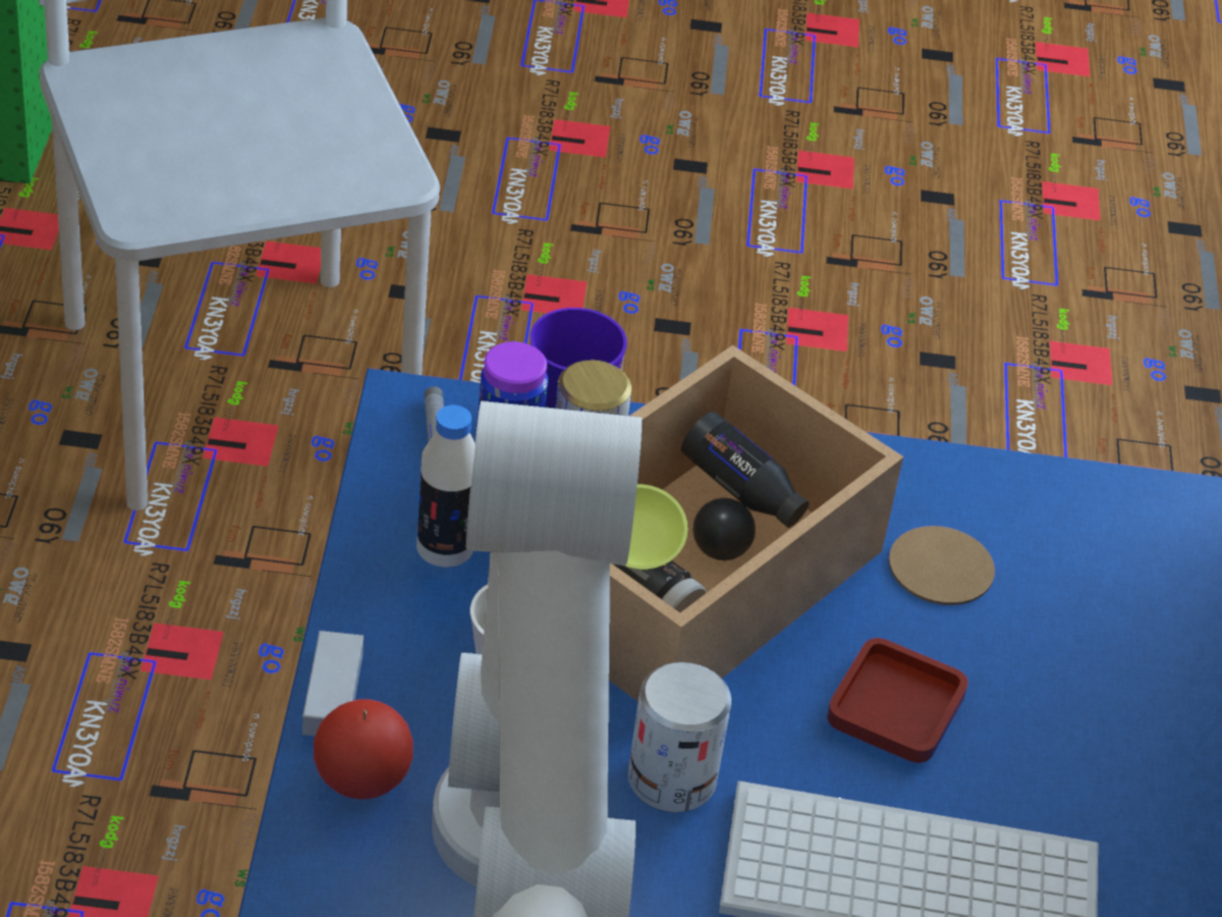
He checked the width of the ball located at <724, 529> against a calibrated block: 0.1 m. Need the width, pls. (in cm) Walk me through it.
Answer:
True size = 10.0 cm, as given
There's nothing to calculate: the width is 10.0 cm.
